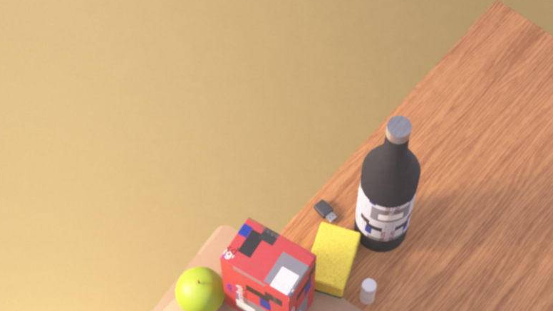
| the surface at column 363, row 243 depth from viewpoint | 5.3 ft. |
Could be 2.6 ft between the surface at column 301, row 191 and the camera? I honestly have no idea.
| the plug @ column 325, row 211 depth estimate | 5.3 ft. |
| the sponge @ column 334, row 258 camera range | 5.1 ft. |
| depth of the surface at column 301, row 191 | 7.7 ft. |
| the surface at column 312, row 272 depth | 4.8 ft. |
